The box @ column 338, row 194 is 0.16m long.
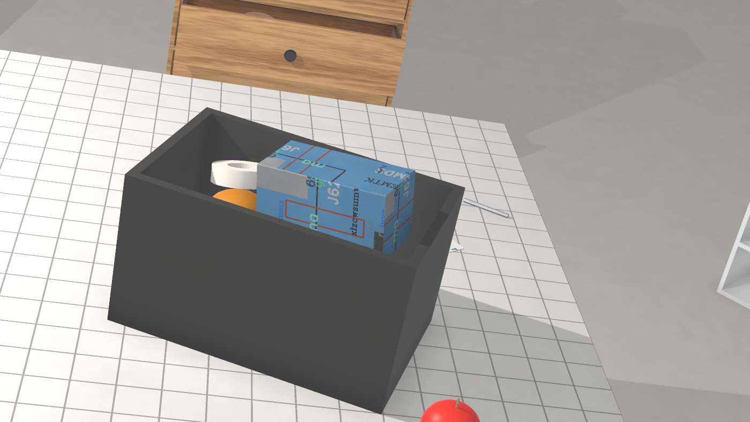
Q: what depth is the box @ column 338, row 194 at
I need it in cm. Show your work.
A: True size ≈ 16.0 cm (as stated)
Edge pixels: (257, 176), (412, 214)
Apparent size = √((412 - 257)² + (214 - 176)²) = 160 px
Focal length ≈ 1320 px
Depth = focal length · true size / apparent size = 1320 · 16.0 / 160 = 132.0 cm
